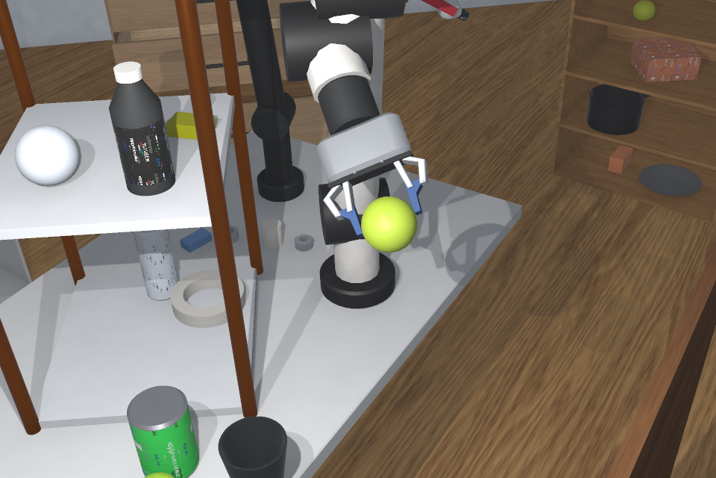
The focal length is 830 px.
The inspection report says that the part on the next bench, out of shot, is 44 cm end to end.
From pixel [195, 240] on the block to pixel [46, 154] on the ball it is 50.5 cm.
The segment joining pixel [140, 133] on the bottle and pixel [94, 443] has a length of 44.5 cm.
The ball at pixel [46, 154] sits 97.3 cm from the camera.
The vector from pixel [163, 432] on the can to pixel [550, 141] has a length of 223.8 cm.
